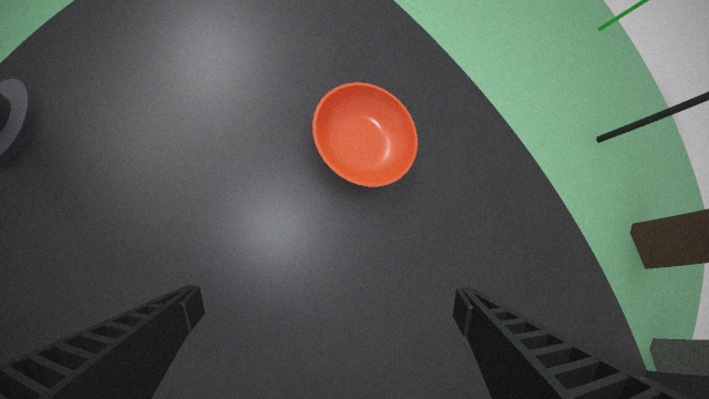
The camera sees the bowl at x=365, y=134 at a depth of 12.5 inches.
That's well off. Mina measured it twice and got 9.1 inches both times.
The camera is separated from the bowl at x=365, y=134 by 9.1 inches.
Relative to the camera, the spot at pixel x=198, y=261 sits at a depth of 7.1 inches.
